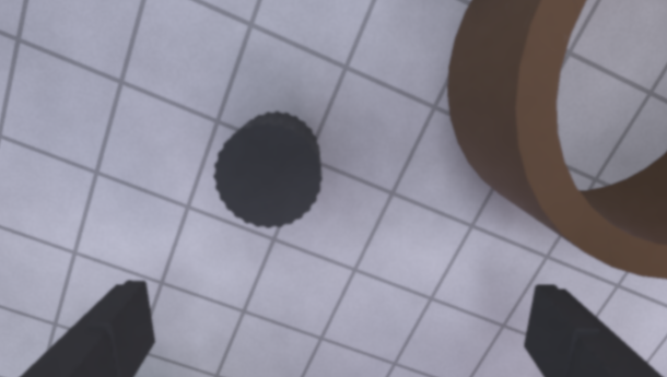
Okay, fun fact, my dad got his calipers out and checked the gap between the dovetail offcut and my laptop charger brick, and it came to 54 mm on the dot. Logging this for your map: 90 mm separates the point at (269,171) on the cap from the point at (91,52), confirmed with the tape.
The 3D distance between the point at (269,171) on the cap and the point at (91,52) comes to 90 mm.
